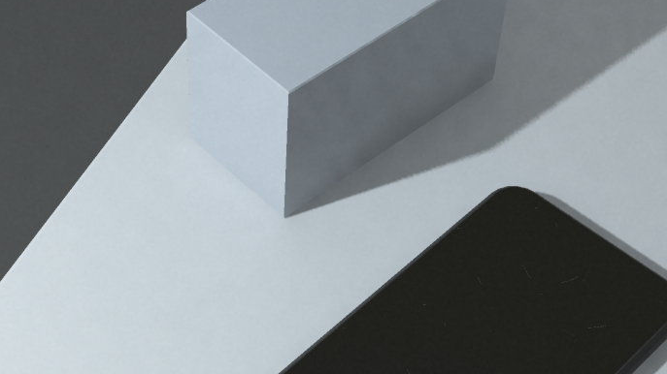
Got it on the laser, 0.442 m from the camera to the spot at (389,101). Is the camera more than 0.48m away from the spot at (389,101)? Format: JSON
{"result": false}
